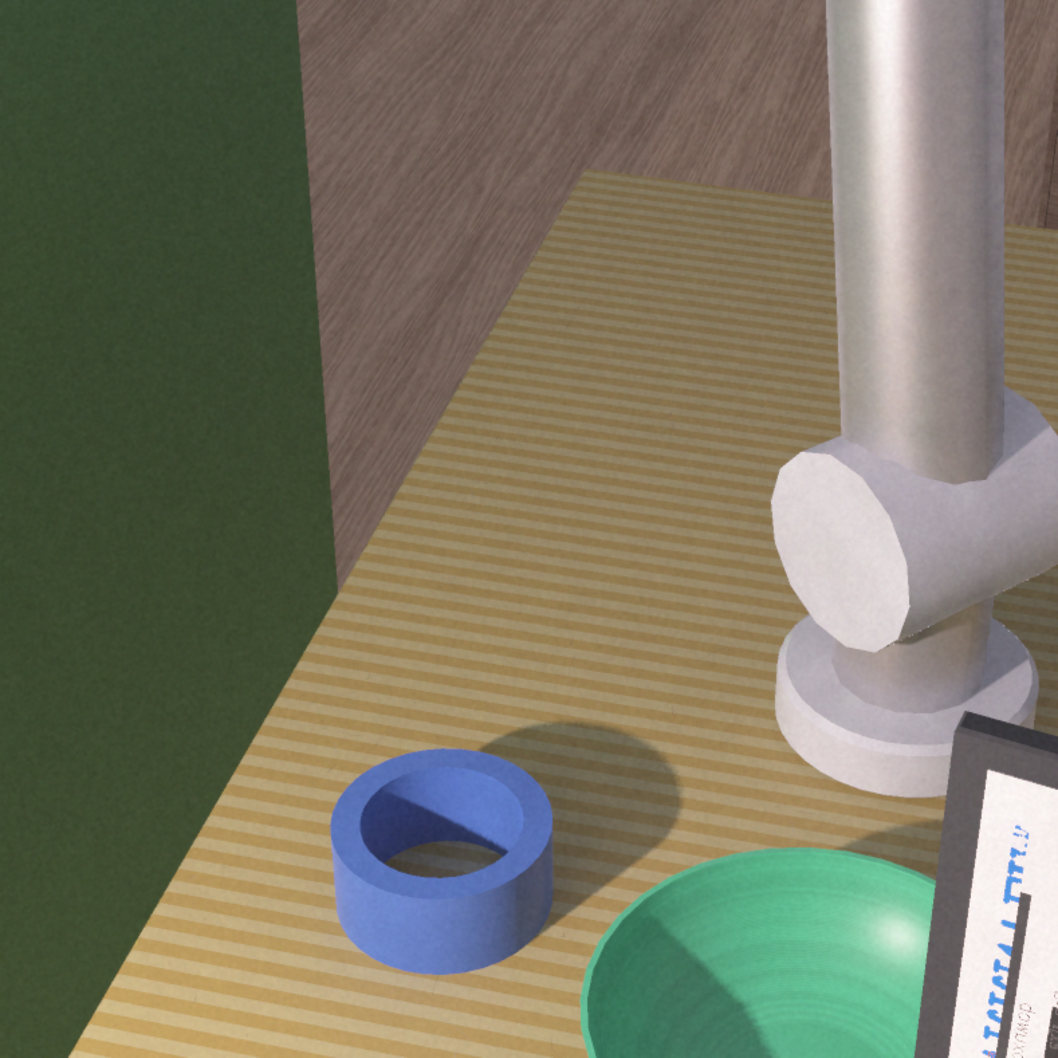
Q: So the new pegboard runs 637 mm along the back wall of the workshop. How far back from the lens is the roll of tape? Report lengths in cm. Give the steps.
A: Real size ≈ 10.0 cm
Endpoints: (333, 861), (551, 861)
Size in pixels = 551 - 333 = 218 px
Focal length ≈ 2360 px
Distance from the camera = focal length × real size / size in pixels = 2360 × 10.0 / 218 = 108.3 cm
